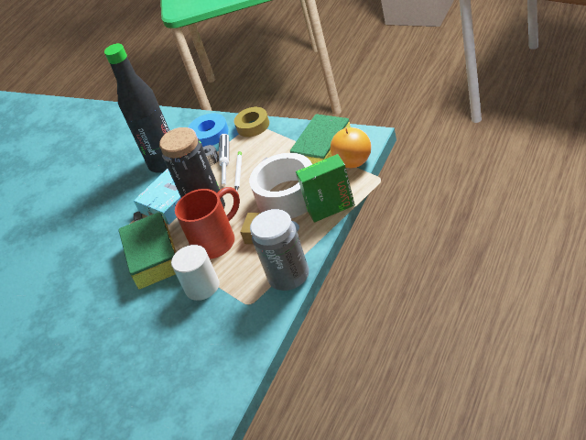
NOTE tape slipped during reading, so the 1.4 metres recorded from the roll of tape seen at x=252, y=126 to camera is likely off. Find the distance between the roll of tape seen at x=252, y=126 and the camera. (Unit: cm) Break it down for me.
Actual size ~ 5.8 cm
Edge pixels: (235, 127), (268, 116)
Apparent size = sqrt((268 - 235)**2 + (127 - 116)**2) = 35 px
Focal length ~ 810 px
Distance from the camera = focal length * actual size / apparent size = 810 * 5.8 / 35 = 134.2 cm
